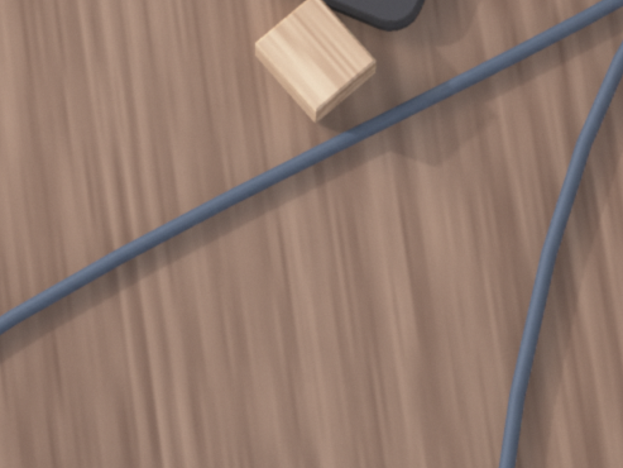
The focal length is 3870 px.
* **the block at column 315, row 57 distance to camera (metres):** 1.22
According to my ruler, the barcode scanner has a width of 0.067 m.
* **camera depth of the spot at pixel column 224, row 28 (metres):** 1.24
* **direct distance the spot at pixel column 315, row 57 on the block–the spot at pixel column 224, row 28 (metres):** 0.04
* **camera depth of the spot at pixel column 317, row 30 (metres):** 1.22
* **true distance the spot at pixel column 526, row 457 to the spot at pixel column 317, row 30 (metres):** 0.15
